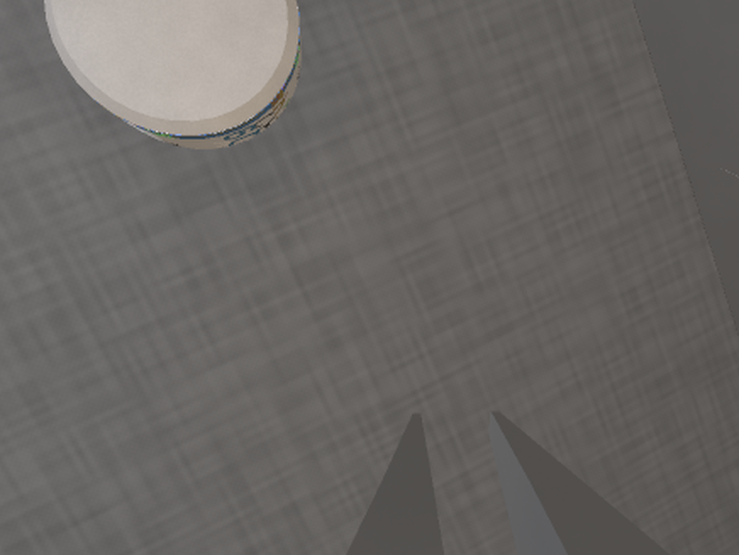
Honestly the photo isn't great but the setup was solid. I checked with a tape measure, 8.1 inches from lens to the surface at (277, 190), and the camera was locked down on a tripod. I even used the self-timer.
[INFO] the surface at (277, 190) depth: 8.1 inches.
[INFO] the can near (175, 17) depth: 6.5 inches.
